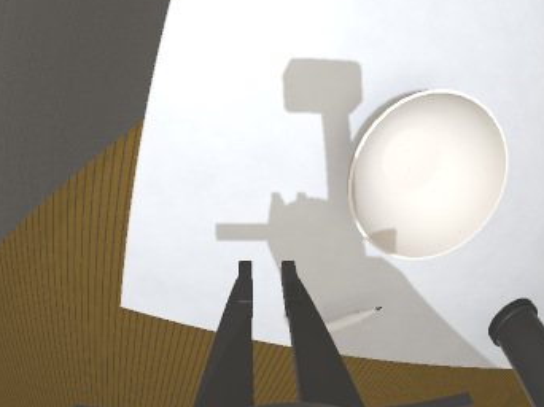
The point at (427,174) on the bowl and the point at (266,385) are 1930 mm apart.
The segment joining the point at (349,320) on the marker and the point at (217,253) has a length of 188 mm.
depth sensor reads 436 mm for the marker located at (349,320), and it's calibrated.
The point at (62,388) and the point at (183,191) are 2489 mm apart.
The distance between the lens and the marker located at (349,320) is 436 mm.
